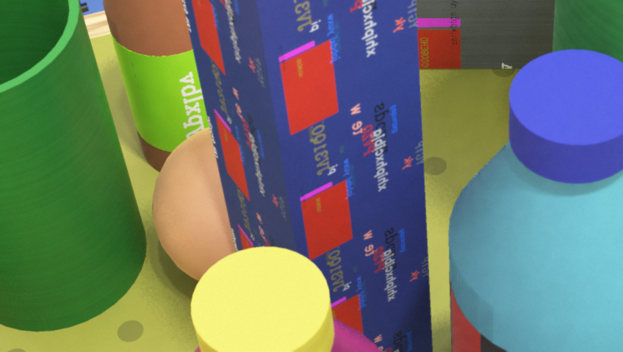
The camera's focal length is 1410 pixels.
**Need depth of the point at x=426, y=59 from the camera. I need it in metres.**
0.55m.

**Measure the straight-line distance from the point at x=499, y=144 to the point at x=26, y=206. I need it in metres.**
0.182m.

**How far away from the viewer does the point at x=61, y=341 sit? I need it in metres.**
0.484m.

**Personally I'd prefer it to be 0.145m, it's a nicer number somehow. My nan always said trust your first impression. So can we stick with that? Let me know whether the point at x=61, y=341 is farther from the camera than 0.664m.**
No.

